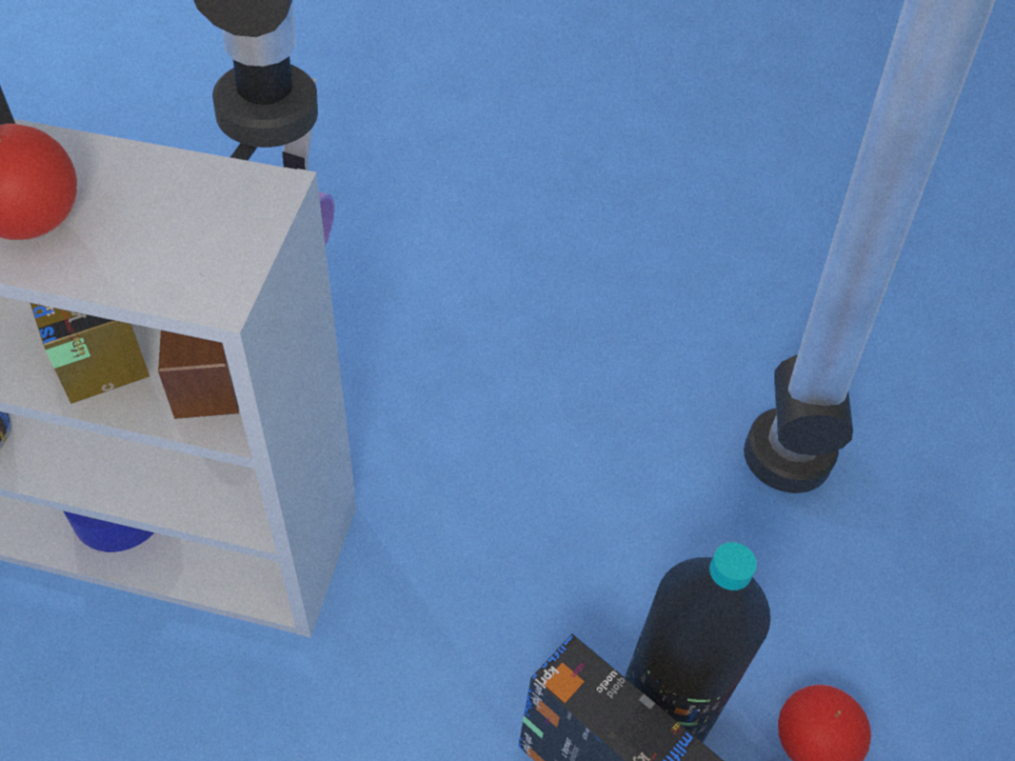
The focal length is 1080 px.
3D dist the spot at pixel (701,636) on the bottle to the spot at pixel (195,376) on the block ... 42 centimetres
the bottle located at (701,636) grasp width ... 8.3 centimetres
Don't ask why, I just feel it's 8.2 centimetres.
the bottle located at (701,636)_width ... 8.3 centimetres
